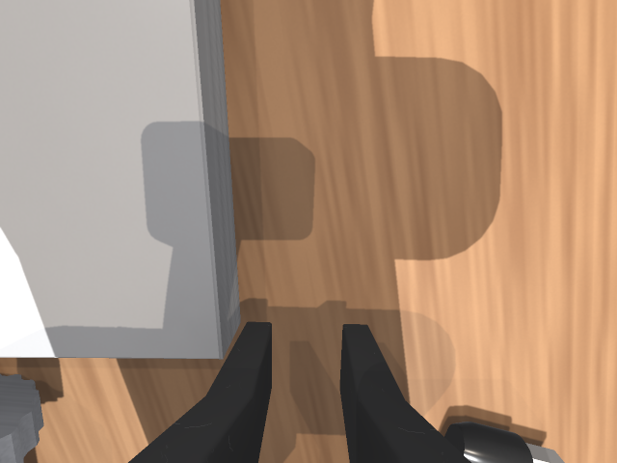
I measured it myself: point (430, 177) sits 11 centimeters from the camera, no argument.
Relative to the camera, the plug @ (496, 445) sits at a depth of 12 centimeters.
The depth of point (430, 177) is 11 centimeters.
